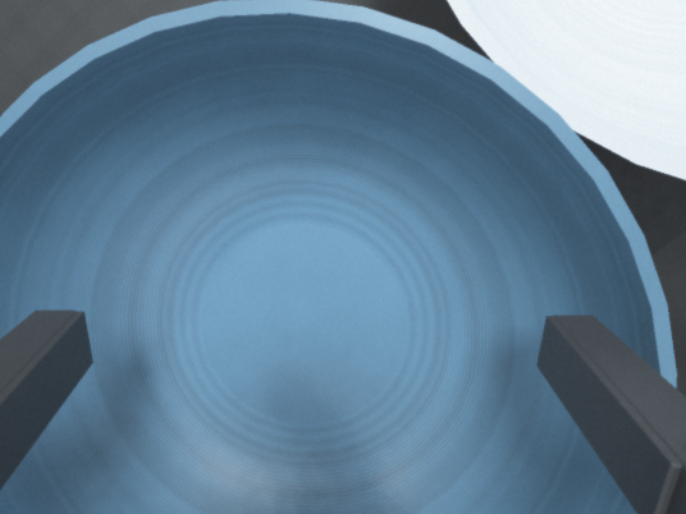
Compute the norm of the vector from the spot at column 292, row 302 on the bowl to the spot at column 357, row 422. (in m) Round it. ~0.04m
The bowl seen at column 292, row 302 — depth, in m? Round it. Maybe 0.16m.
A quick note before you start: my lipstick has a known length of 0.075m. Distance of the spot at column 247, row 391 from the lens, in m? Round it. The spot at column 247, row 391 sits about 0.16m away.
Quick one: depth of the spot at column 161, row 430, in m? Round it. Looks like 0.16m.
